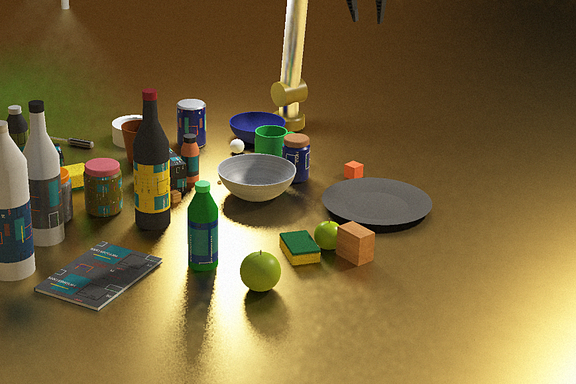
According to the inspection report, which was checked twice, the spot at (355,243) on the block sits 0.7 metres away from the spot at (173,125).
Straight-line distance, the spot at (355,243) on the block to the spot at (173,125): 0.7 metres.
